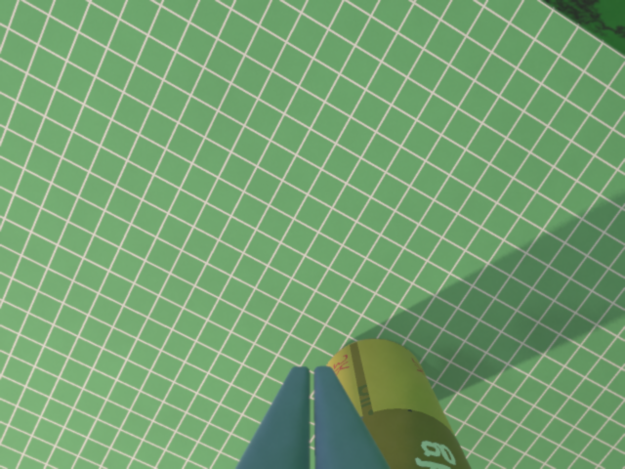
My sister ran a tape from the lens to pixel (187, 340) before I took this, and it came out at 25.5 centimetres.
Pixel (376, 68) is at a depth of 22 centimetres.
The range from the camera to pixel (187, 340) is 25.5 centimetres.
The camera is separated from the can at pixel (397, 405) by 18.6 centimetres.
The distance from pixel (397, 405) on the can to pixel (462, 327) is 8.9 centimetres.
